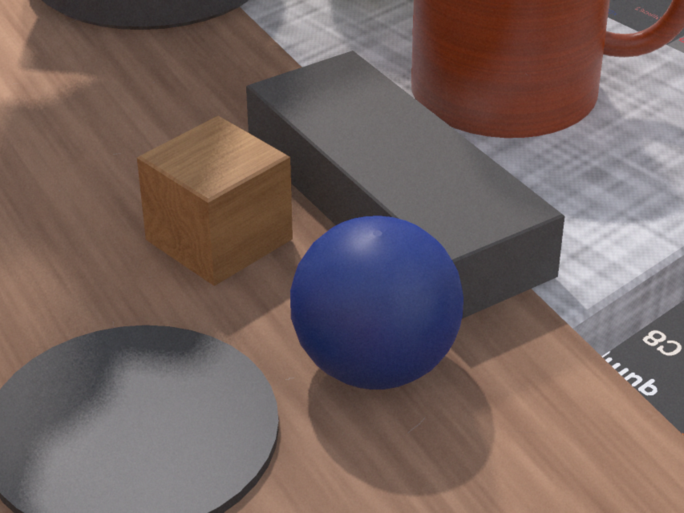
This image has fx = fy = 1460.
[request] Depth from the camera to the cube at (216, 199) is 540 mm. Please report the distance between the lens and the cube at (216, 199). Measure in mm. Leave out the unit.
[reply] 540
